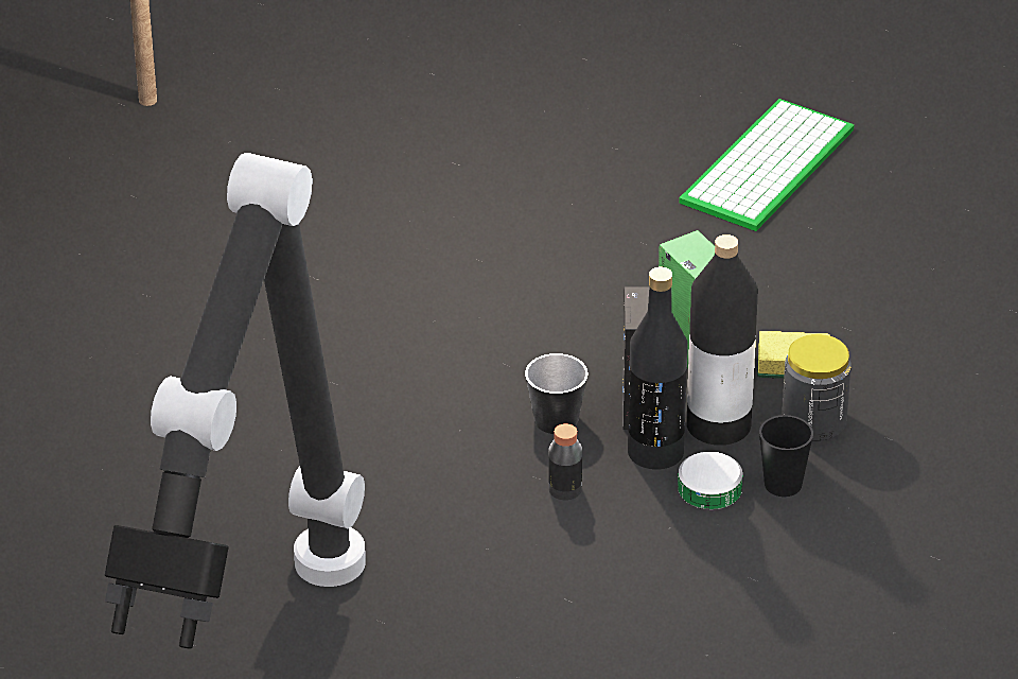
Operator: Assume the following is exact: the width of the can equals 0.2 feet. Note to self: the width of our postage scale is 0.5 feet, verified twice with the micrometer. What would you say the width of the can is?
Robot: 0.2 feet
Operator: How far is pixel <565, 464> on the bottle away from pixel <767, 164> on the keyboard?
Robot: 1.9 feet
